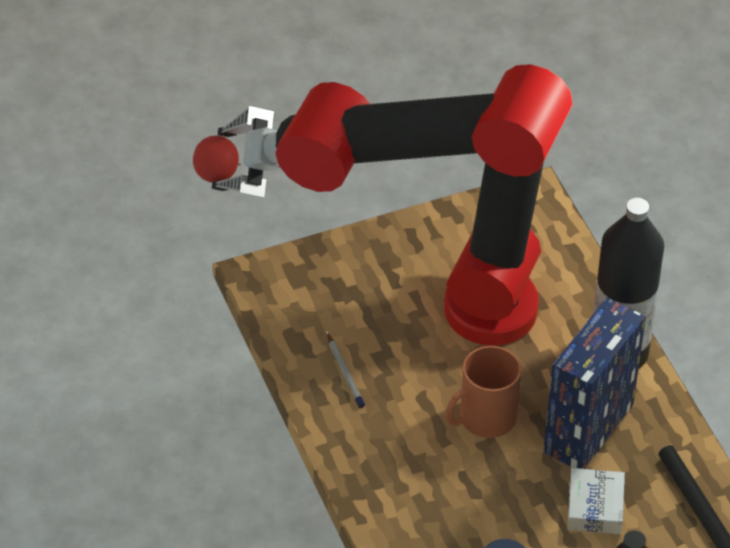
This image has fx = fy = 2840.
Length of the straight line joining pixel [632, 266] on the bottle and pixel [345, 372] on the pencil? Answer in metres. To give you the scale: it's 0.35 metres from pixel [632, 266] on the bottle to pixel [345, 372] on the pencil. 0.35 metres.
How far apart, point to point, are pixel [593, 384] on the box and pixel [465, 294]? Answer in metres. Approx. 0.24 metres.
